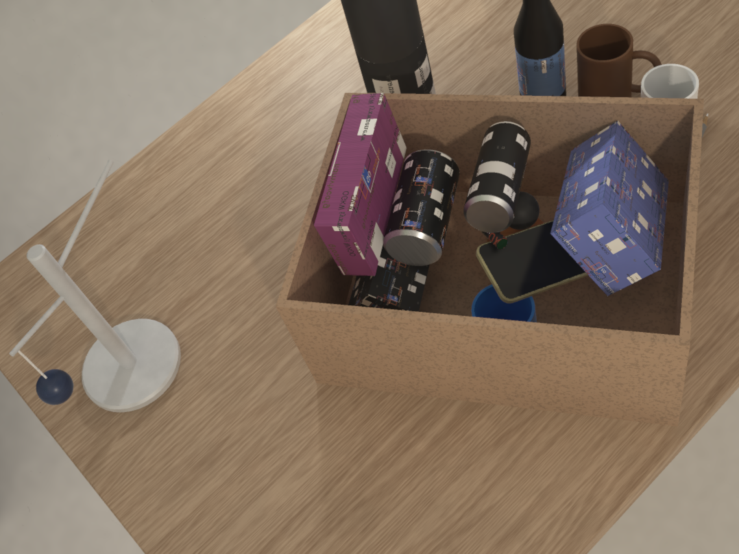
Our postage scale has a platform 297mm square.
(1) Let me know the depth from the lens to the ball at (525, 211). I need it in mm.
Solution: 1030
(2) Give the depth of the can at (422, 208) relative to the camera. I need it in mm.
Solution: 1018
